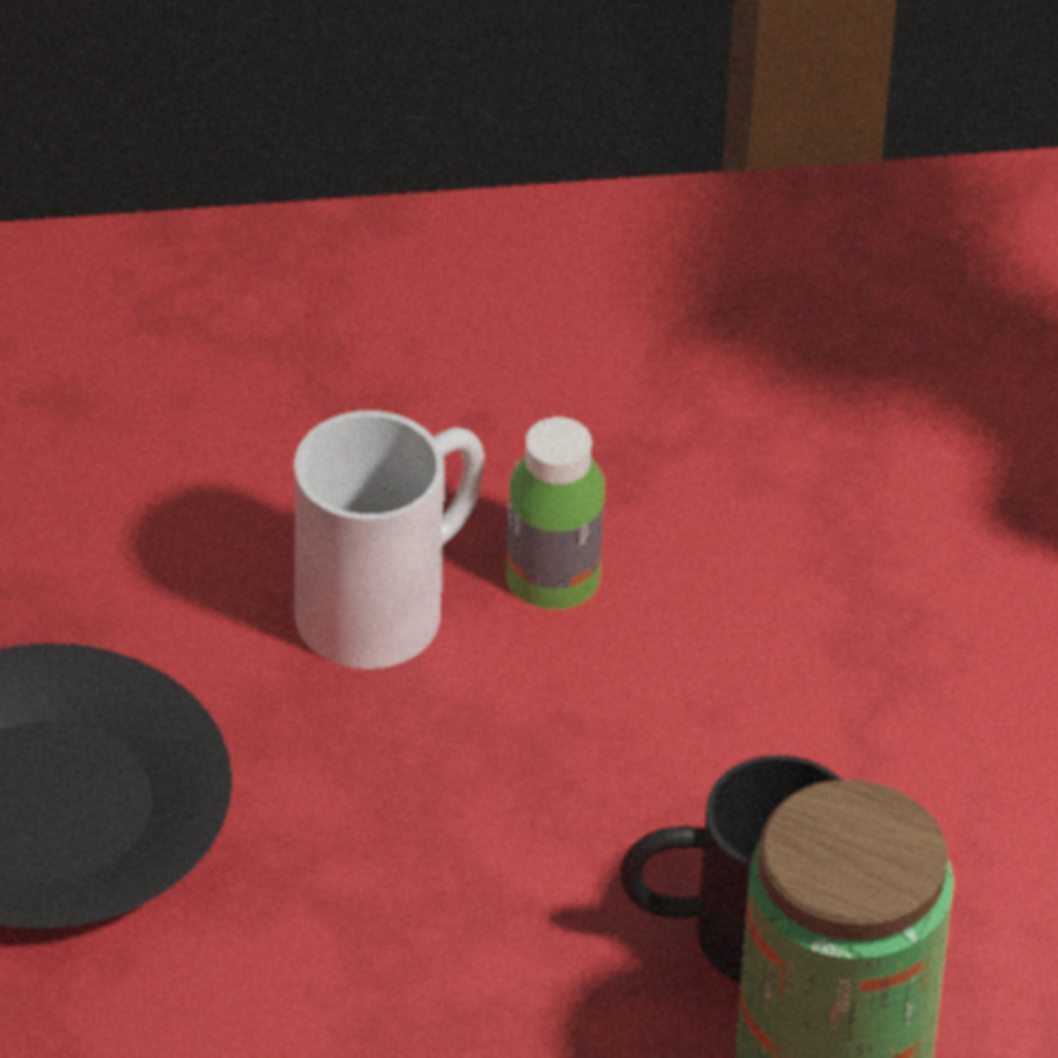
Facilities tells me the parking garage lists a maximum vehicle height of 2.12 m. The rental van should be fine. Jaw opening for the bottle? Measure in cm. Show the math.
Depth ≈ 297.9 cm
Endpoints: (508, 512), (601, 515)
Size in the image = √((601 - 508)² + (515 - 512)²) = 93 px
Focal length ≈ 6390 px
Actual size = depth · size in the image / focal length = 297.9 · 93 / 6390 = 4.3 cm
